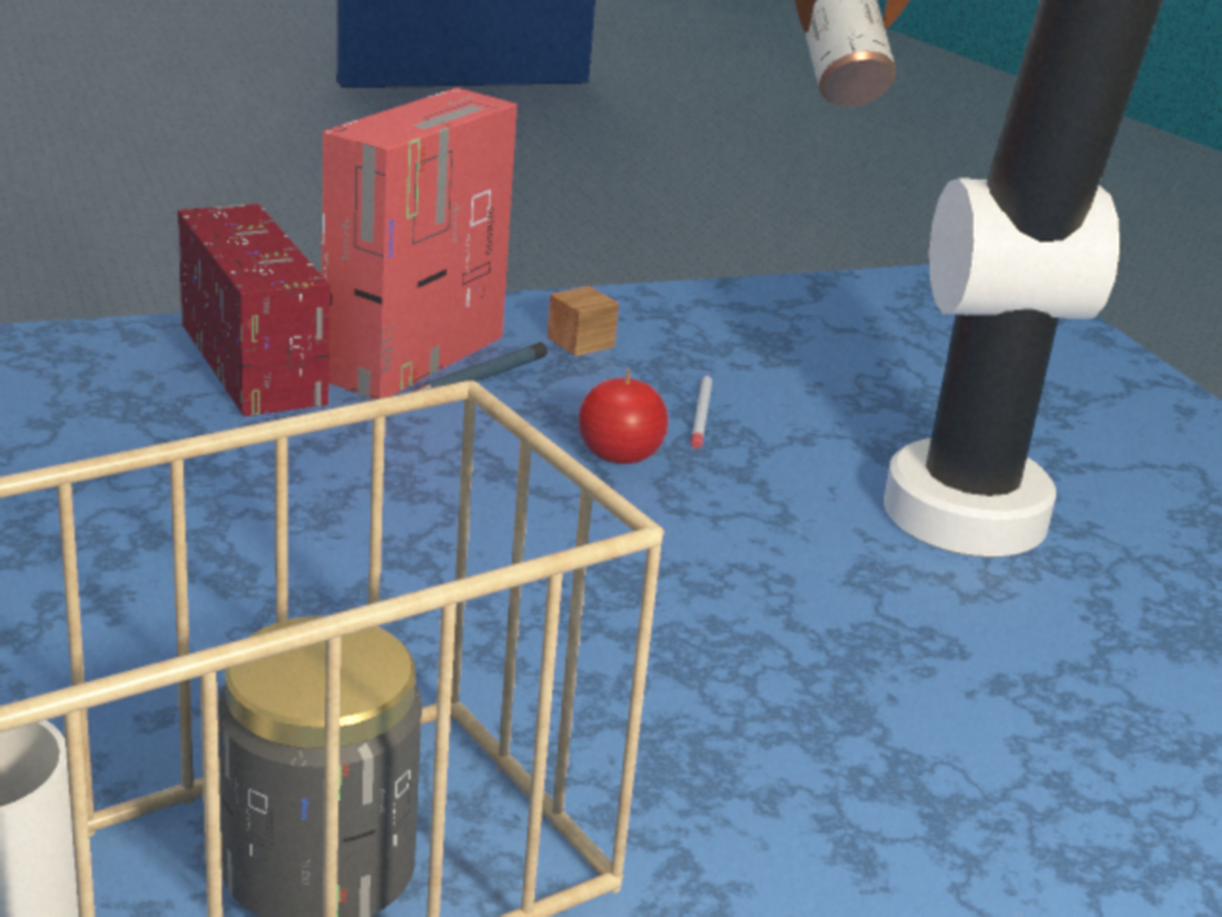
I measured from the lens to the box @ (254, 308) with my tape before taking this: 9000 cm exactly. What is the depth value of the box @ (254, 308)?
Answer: That 9000 cm doesn't fit this picture. I'd estimate 115.6 cm.
